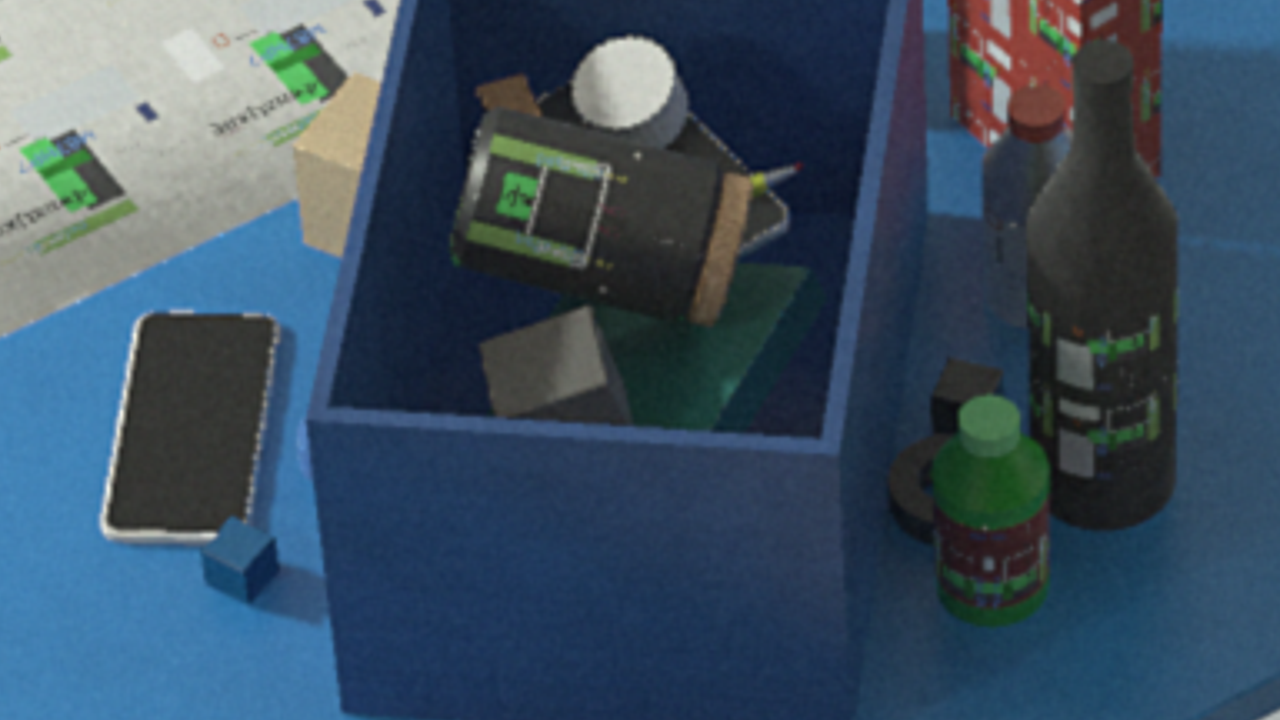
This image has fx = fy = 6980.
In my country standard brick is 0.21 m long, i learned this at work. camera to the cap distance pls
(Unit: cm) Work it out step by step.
Actual span: about 6.0 cm
Endpoints: (576, 74), (686, 103)
Span in the image = sqrt((686 - 576)^2 + (103 - 74)^2) = 114 px
Depth = focal length * actual span / span in the image = 6980 * 6.0 / 114 = 367.4 cm
